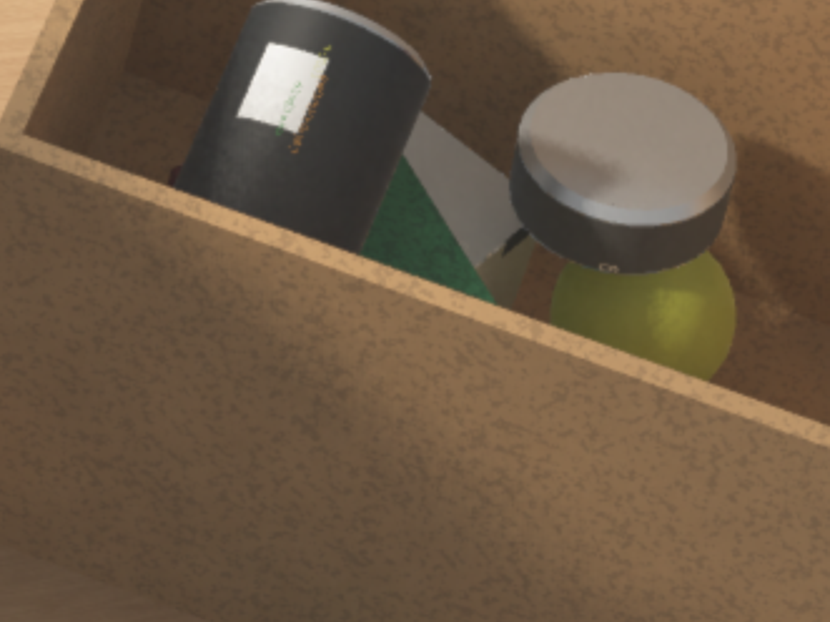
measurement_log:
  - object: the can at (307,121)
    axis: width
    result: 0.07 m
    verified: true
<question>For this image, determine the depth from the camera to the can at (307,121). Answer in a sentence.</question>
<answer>The camera is 1.98 m from the can at (307,121).</answer>
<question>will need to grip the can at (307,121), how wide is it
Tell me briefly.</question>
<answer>0.07 m</answer>
